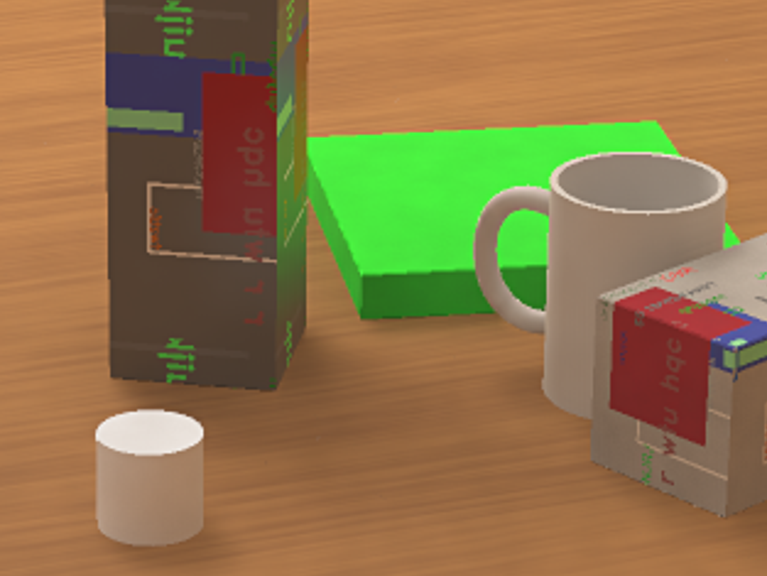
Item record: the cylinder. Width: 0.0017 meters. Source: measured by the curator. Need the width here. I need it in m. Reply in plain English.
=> That 0.0017 meters doesn't fit this picture. I'd estimate 0.04 meters.
